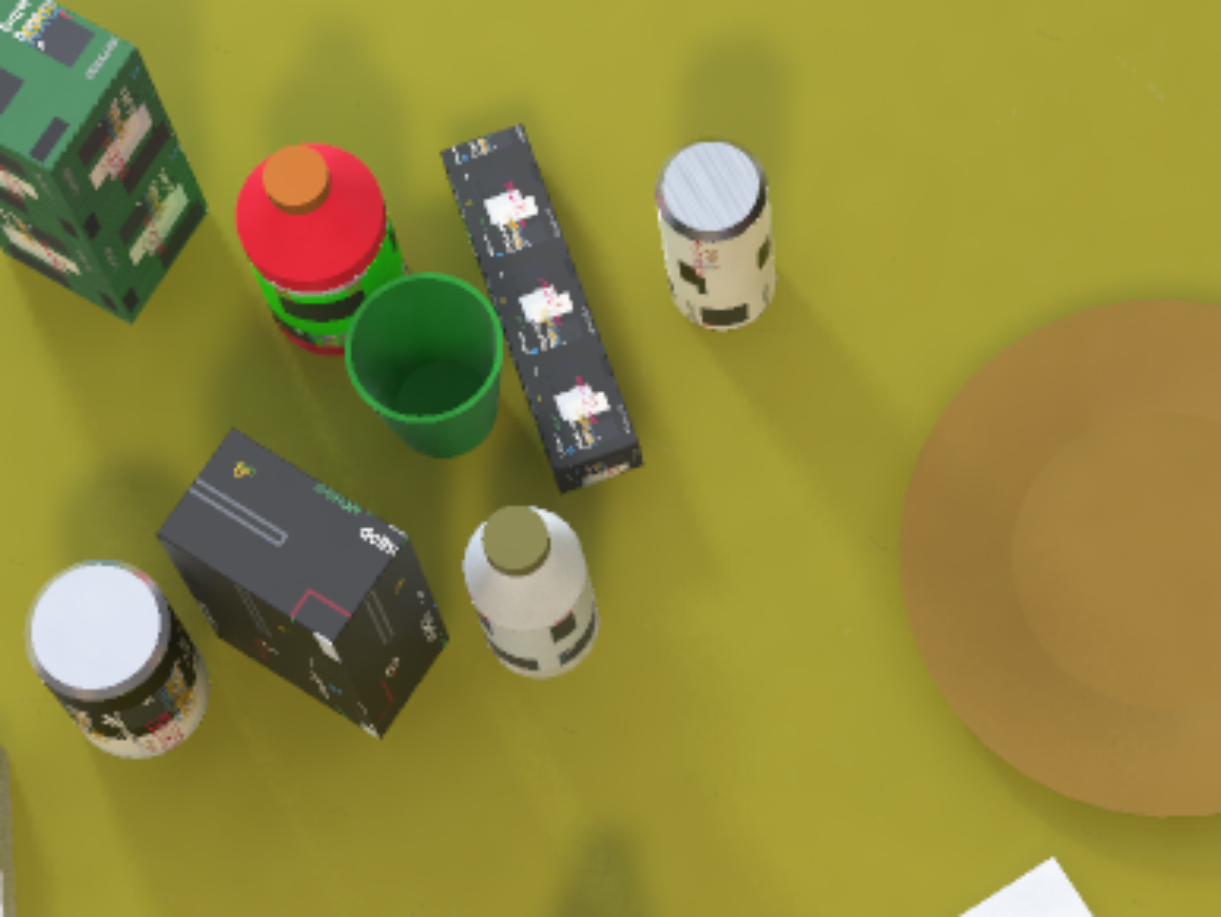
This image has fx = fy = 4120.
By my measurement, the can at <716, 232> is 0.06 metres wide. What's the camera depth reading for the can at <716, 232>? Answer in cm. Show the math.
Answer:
True size = 6.0 cm, as given
Opposite edges: (663, 239), (770, 228)
Size in pixels = sqrt((770 - 663)^2 + (239 - 228)^2) = 108 px
Depth = focal length * true size / size in pixels = 4120 * 6.0 / 108 = 228.9 cm
